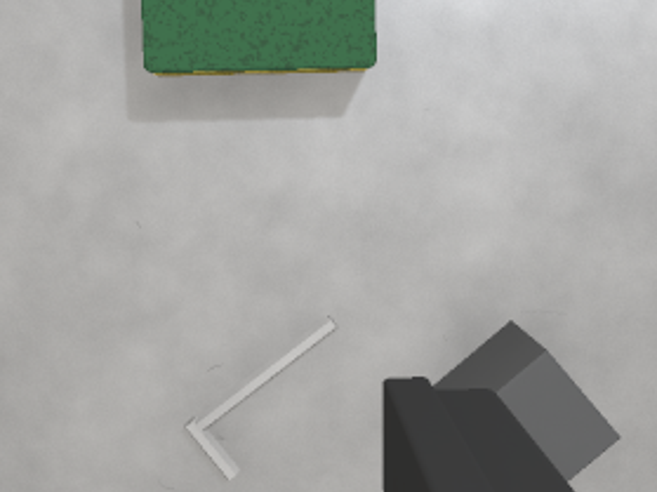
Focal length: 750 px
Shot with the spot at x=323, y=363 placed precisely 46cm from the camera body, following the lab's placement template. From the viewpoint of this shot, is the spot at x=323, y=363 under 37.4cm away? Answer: no
